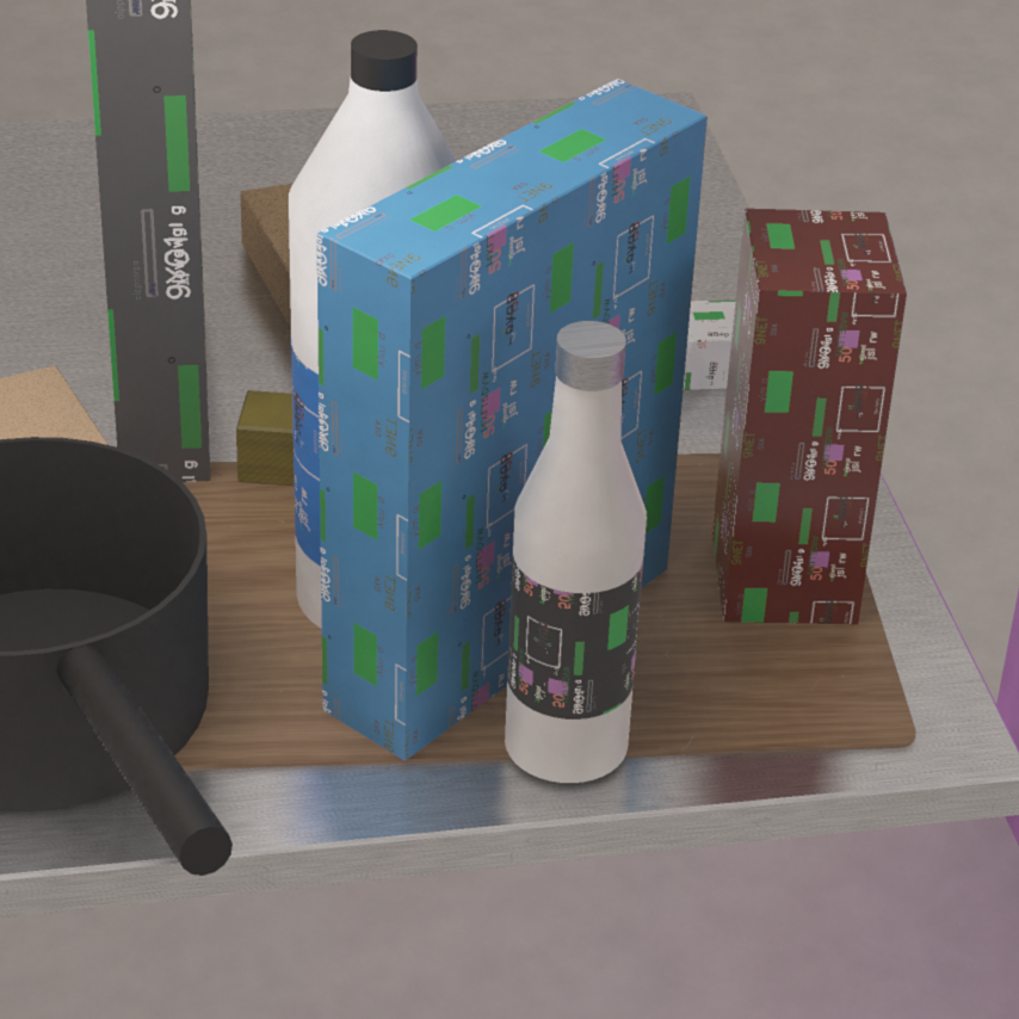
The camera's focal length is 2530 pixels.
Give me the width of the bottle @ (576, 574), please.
about 59 millimeters
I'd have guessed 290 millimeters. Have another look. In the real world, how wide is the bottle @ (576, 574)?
about 59 millimeters
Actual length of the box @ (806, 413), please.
about 215 millimeters
